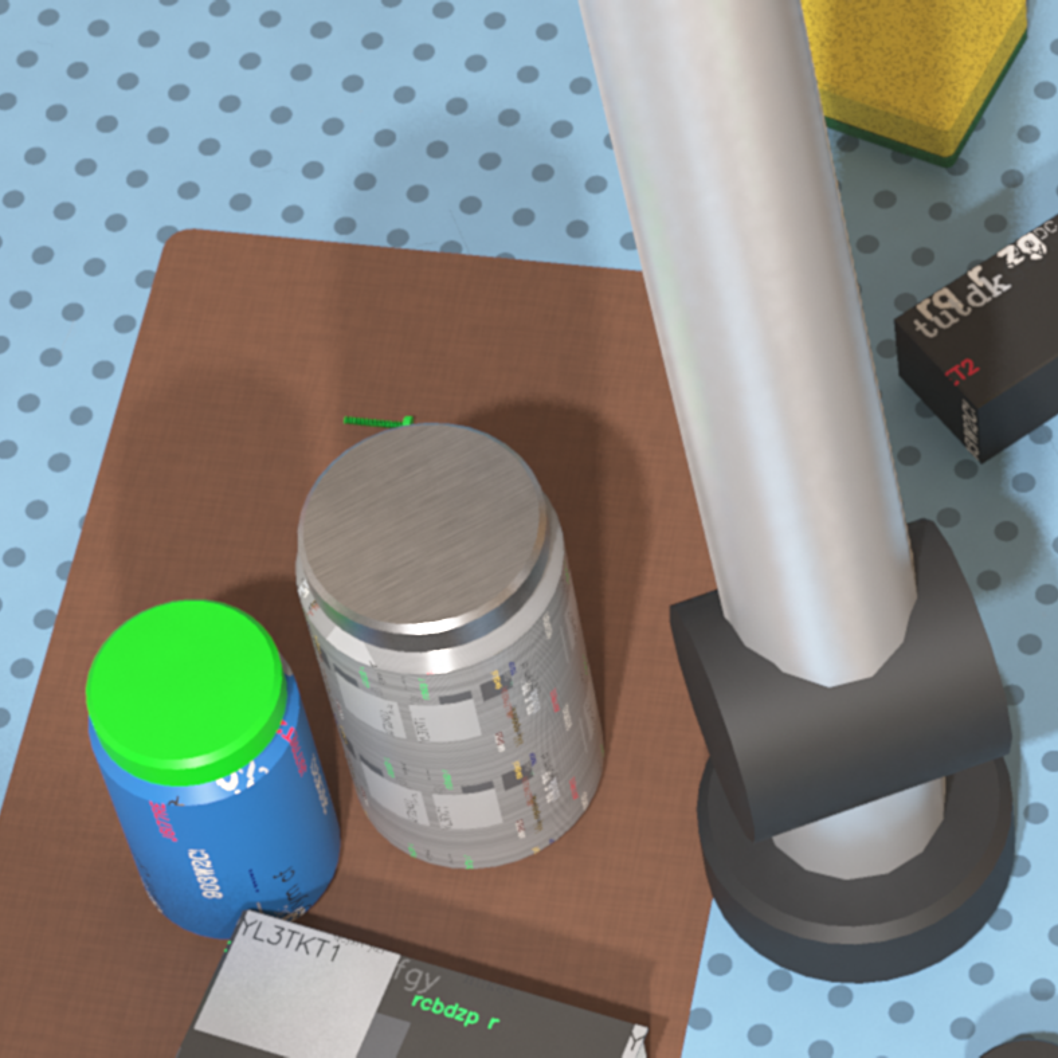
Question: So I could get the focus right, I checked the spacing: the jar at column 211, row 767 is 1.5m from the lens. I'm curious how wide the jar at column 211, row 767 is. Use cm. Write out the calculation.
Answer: Distance from the camera ≈ 150.0 cm (from the question)
Opposite edges: (111, 797), (312, 737)
Span in pixels = √((312 − 111)² + (797 − 737)²) = 210 px
Focal length ≈ 4900 px
Real span = distance from the camera × span in pixels ÷ focal length = 150.0 × 210 ÷ 4900 = 6.4 cm
